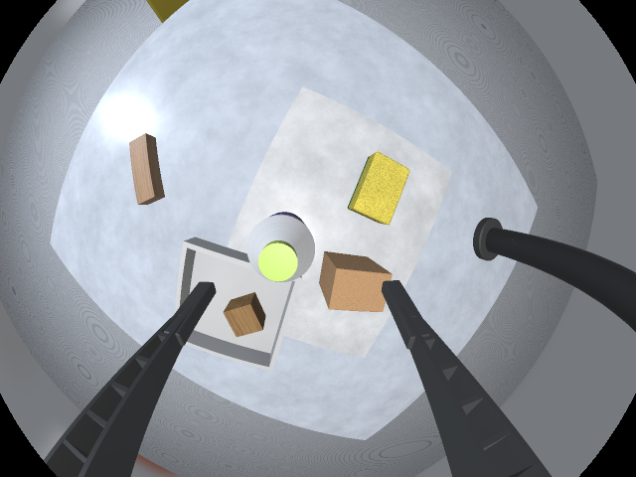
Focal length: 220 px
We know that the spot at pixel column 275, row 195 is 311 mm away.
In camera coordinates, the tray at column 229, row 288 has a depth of 320 mm.
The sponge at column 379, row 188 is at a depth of 290 mm.
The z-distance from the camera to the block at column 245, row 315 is 284 mm.
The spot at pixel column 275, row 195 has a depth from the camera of 311 mm.
